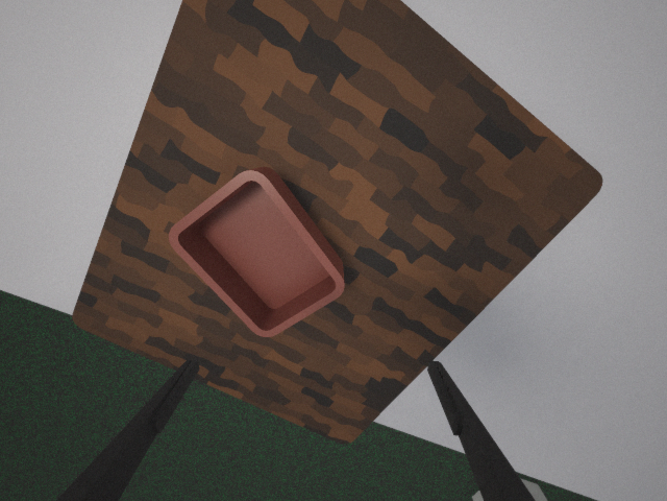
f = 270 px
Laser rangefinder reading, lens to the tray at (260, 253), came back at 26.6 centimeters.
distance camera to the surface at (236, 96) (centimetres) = 22
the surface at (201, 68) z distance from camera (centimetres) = 21.3
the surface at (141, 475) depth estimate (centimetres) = 167.8
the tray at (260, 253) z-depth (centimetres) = 26.6
